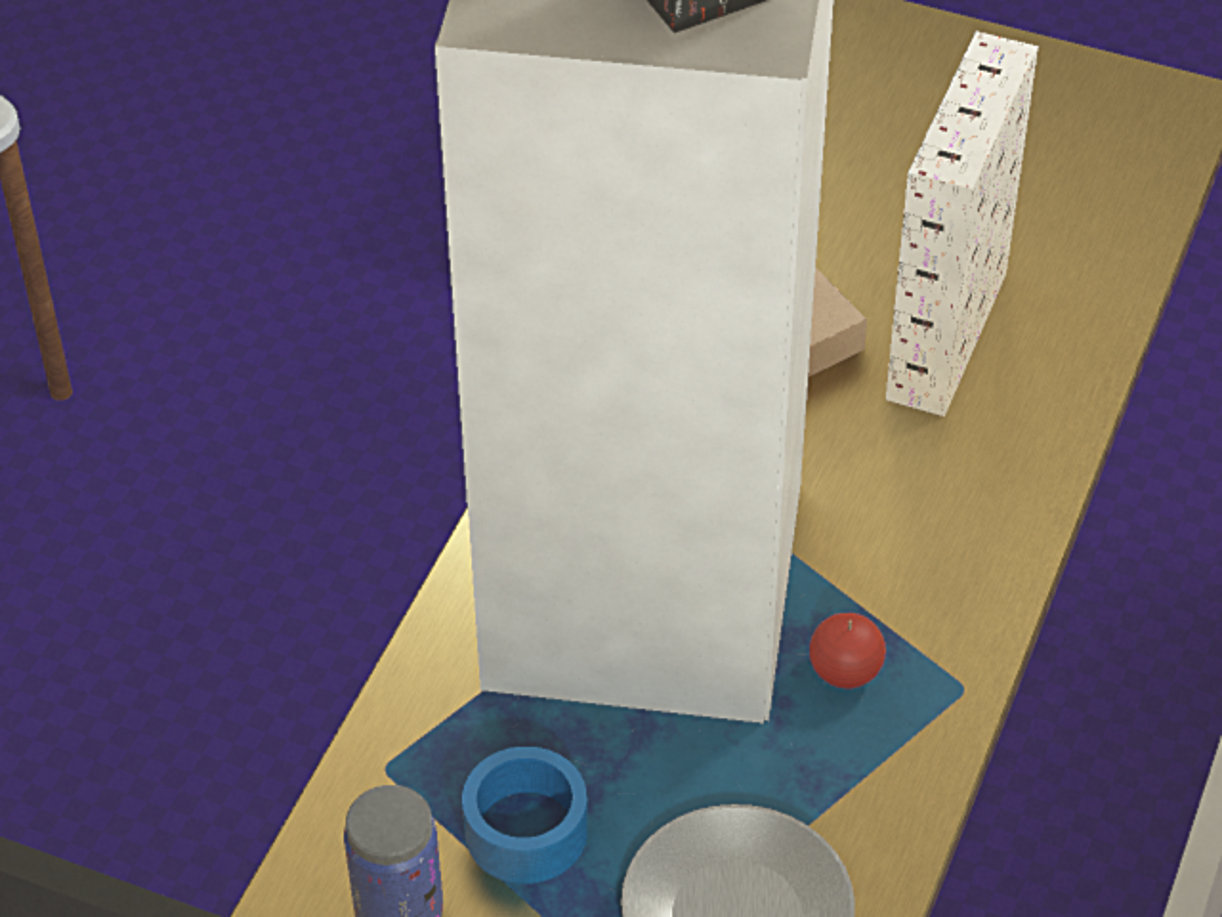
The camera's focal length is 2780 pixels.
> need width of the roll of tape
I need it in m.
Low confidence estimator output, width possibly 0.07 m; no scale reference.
0.09 m.
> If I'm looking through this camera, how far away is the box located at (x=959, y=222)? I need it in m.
2.35 m.
